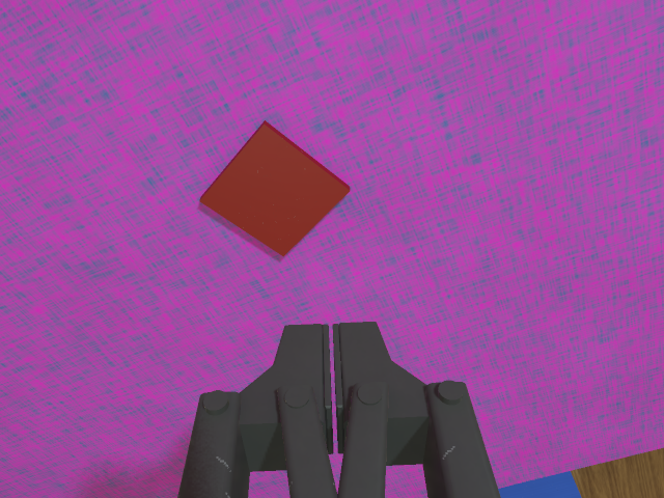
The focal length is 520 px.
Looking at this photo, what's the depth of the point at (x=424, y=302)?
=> 276 millimetres
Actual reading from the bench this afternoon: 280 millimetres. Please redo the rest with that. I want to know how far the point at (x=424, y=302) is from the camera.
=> 280 millimetres
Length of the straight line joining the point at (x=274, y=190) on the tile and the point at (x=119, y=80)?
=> 76 millimetres
